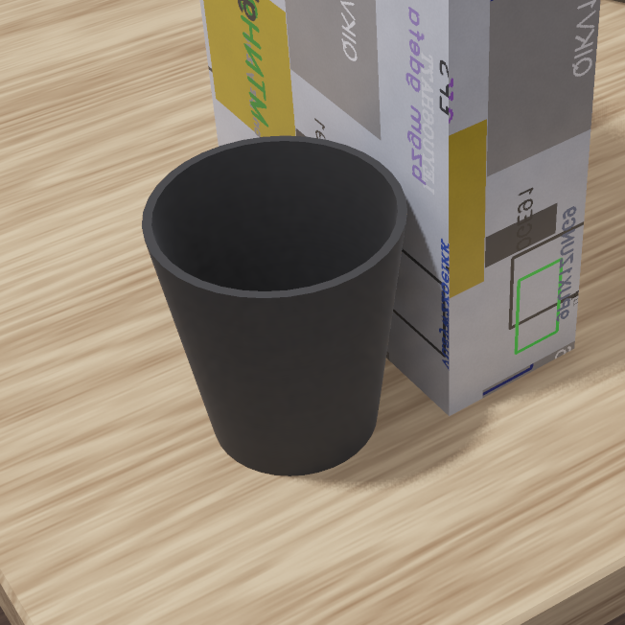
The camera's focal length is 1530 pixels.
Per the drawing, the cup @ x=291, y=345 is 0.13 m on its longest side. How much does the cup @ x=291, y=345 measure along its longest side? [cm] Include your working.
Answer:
True size = 13.0 cm (from the question)
So the length is 13.0 cm.
